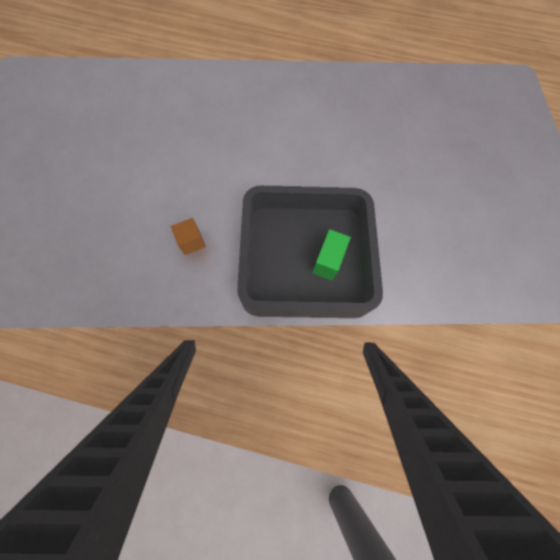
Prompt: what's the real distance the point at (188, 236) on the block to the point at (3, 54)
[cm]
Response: Estimated: 35.7 centimetres.

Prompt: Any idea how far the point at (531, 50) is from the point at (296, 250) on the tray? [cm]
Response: It comes to 42.3 centimetres.

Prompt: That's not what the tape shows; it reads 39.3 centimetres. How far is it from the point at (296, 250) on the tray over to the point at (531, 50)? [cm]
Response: Based on your figure, 39.3 centimetres.

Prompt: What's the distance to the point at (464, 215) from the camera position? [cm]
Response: It's 27.2 centimetres away.

